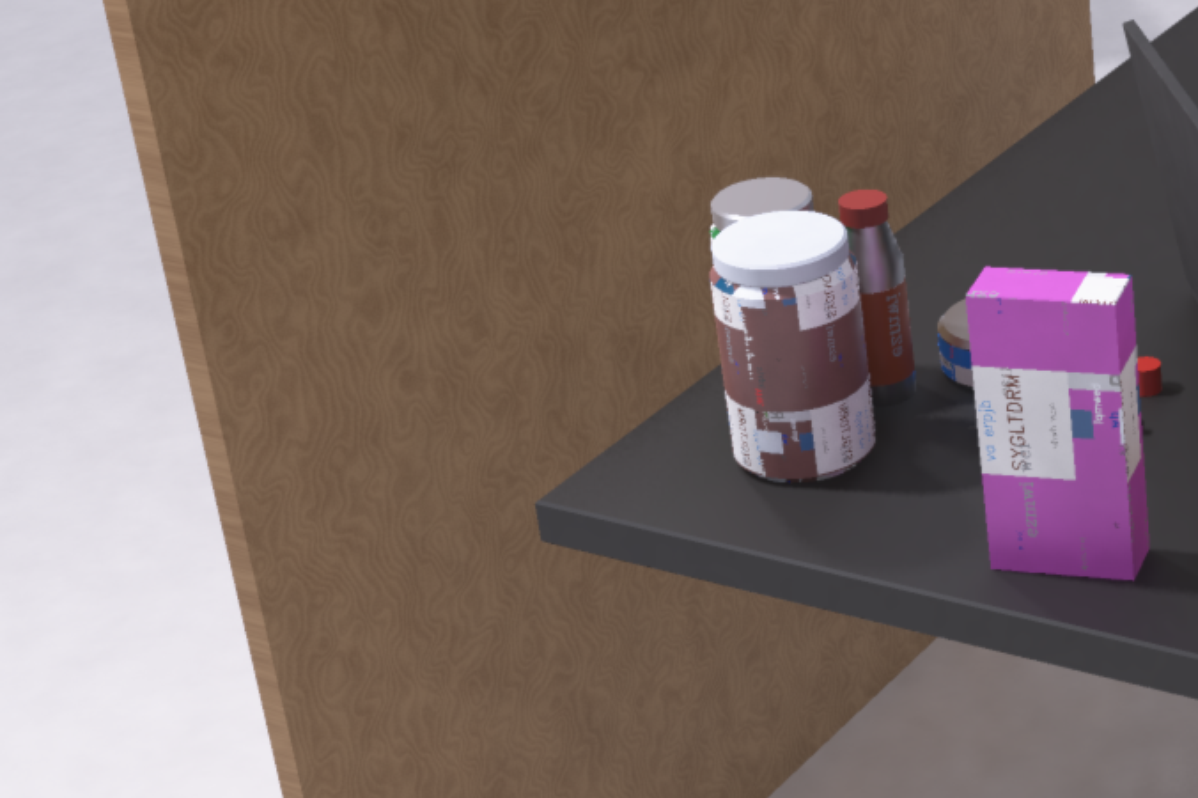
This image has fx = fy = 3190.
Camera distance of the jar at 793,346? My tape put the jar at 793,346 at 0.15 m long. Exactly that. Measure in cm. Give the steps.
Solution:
Actual size = 15.0 cm (your figure)
Opposite edges: (775, 211), (809, 481)
Size in the image = sqrt((809 - 775)^2 + (481 - 211)^2) = 272 px
Distance = focal length * actual size / size in the image = 3190 * 15.0 / 272 = 175.9 cm
